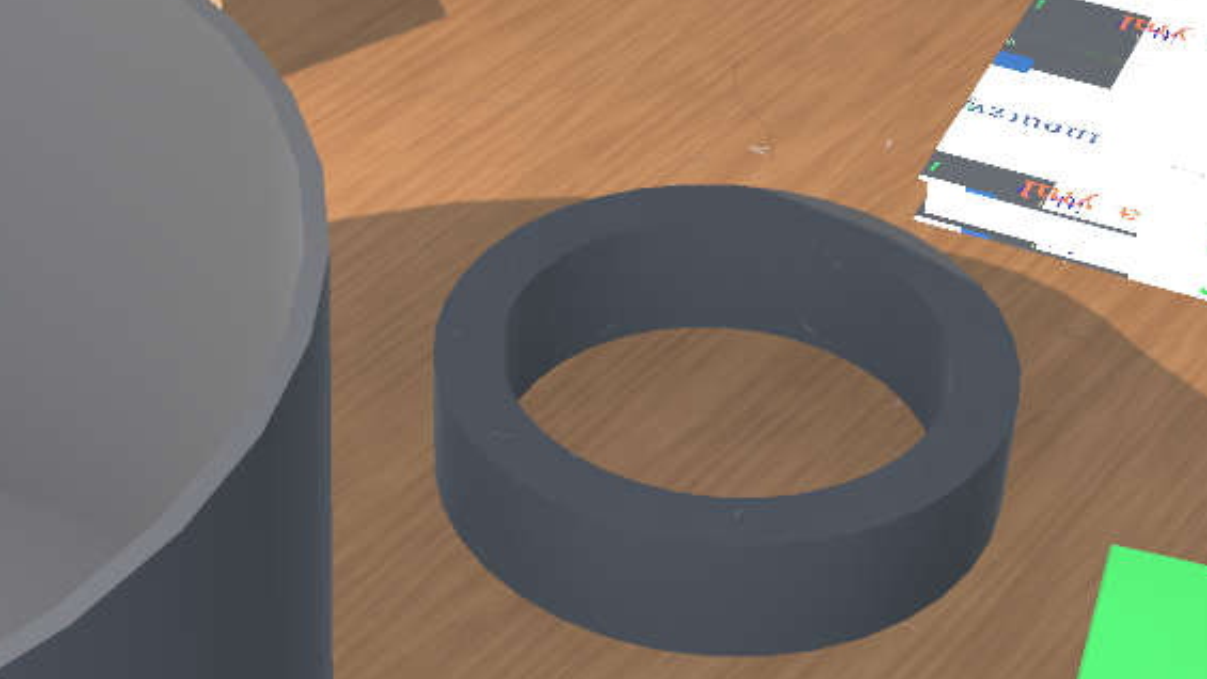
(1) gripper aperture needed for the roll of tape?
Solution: 3.7 inches
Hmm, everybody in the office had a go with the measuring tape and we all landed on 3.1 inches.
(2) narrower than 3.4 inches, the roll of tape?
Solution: Yes
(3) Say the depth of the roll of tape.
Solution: 13.8 inches
